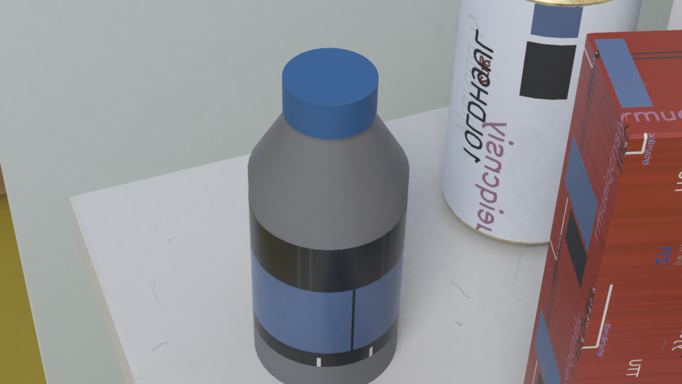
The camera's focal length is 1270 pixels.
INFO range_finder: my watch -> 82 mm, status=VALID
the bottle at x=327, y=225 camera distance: 399 mm.
